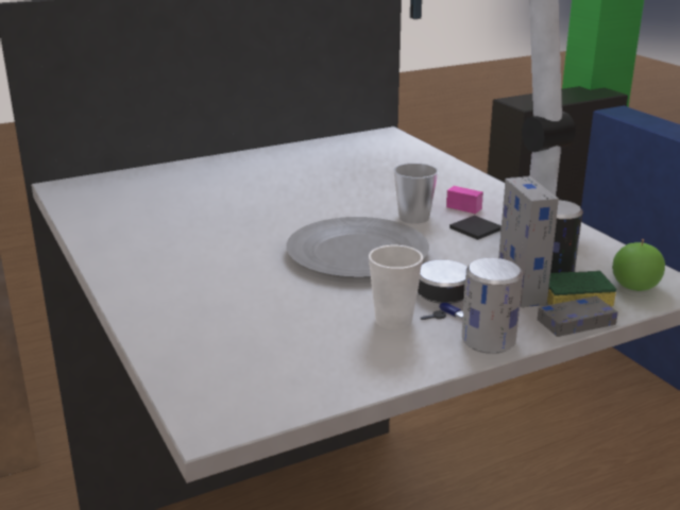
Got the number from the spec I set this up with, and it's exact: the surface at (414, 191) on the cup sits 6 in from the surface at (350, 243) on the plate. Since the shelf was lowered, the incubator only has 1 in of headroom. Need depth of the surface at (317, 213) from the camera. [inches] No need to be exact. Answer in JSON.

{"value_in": 61}

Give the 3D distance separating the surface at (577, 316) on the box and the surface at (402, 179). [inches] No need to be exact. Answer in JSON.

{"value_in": 17}

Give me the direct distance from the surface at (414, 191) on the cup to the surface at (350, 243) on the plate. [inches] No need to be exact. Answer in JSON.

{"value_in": 6}

